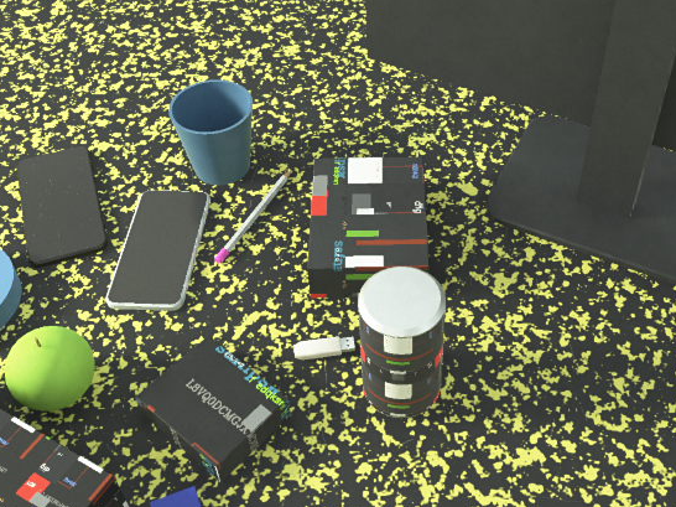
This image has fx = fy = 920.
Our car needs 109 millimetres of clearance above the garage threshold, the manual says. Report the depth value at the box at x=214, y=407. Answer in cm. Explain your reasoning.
Physical size: about 10.0 cm
Opposite edges: (170, 366), (258, 444)
Size in pixels = sqrt((258 - 170)^2 + (444 - 366)^2) = 118 px
Distance = focal length * physical size / size in pixels = 920 * 10.0 / 118 = 78.0 cm
